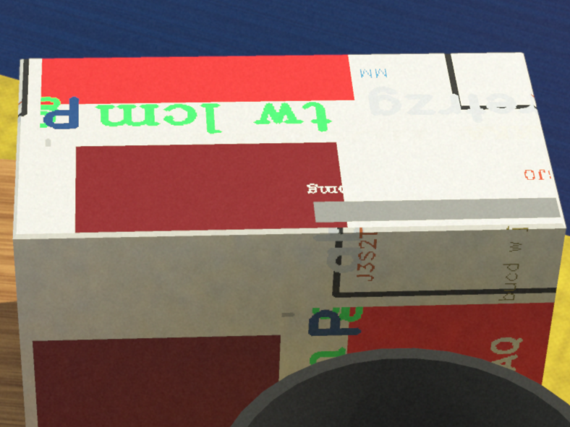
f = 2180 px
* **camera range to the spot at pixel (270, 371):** 20 in
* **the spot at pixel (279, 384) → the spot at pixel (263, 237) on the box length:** 2 in
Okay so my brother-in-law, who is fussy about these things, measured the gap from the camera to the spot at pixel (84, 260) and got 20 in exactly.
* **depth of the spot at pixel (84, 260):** 20 in
